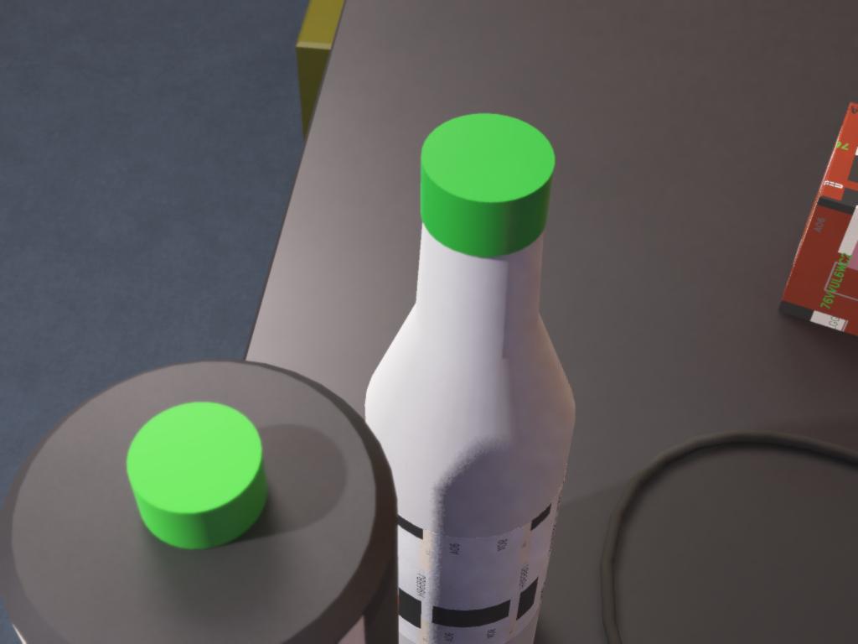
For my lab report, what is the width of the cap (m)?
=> about 0.023 m
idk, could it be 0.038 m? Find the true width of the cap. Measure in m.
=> about 0.023 m
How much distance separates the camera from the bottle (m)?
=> about 0.296 m
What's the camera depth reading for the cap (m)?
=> about 0.203 m
